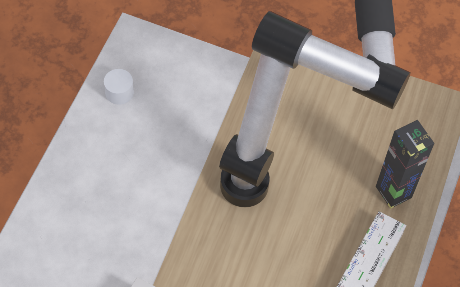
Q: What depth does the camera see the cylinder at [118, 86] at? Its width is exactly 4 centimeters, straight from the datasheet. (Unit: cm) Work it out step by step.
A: True size = 4.0 cm (from the question)
Edges: (104, 88), (132, 85)
Size in the image = √((132 − 104)² + (88 − 85)²) = 28 px
Focal length ≈ 1090 px
Depth = focal length × true size ÷ size in the image = 1090 × 4.0 ÷ 28 = 155.7 cm
